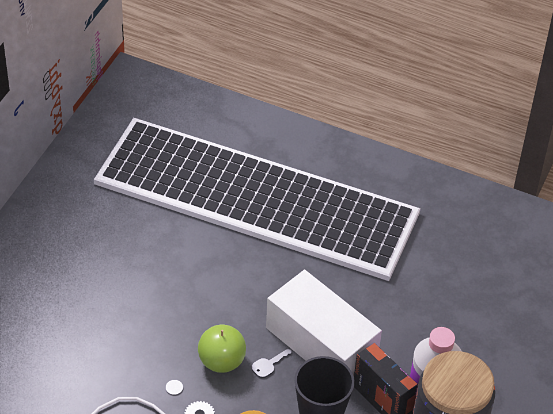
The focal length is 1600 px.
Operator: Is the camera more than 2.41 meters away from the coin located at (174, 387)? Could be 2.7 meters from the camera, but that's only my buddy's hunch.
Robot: no
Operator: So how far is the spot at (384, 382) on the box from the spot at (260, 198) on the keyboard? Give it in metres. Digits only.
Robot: 0.37
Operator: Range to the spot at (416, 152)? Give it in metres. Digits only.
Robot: 3.32
